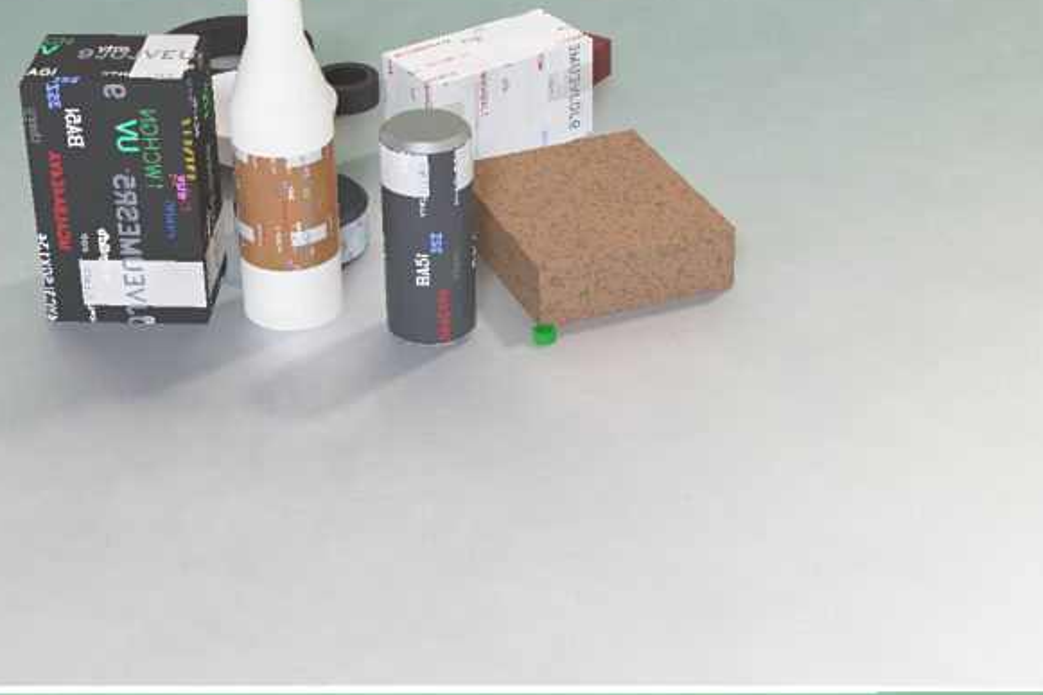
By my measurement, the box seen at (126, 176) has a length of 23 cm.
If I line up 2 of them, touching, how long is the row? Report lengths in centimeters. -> 46 cm
